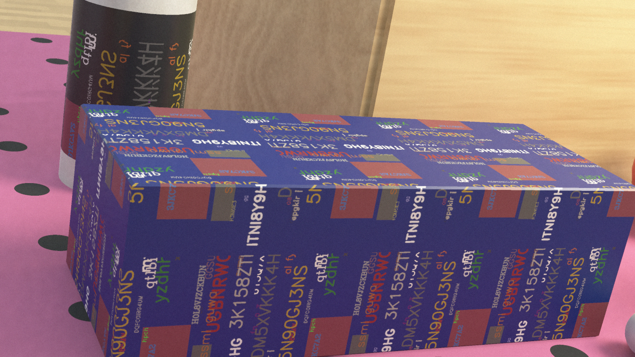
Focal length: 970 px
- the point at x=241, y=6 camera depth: 22 inches
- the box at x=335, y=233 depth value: 13 inches
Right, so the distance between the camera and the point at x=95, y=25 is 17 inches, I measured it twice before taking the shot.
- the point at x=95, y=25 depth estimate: 17 inches
